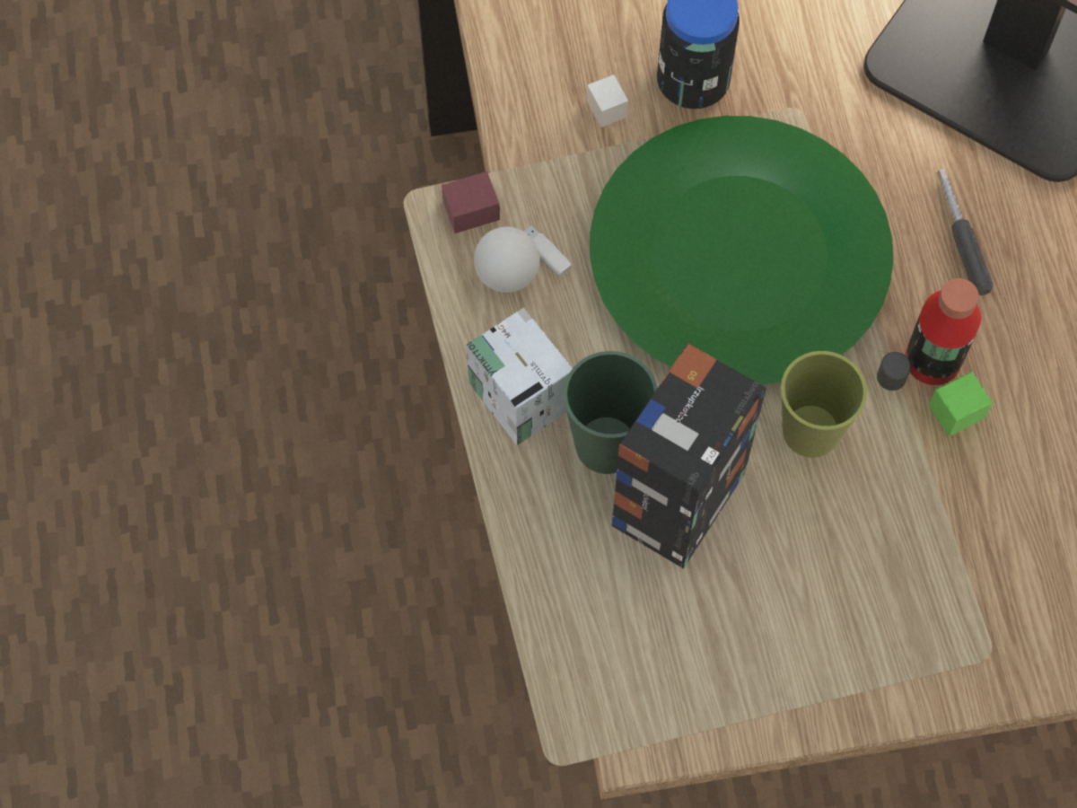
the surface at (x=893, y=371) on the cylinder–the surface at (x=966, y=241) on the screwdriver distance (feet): 0.5
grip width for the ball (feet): 0.2
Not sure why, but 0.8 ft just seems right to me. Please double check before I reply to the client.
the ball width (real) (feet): 0.2
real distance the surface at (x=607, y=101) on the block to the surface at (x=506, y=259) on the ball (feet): 0.6
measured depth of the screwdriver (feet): 6
